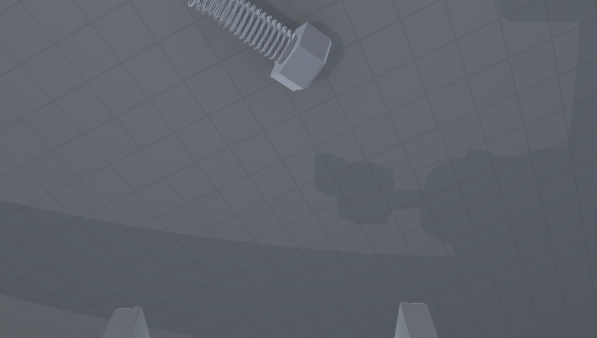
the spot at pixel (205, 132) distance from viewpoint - 22.1 centimeters.
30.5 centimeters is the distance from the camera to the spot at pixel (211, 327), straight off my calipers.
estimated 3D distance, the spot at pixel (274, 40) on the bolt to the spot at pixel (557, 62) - 14 centimeters.
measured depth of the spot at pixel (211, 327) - 30.5 centimeters.
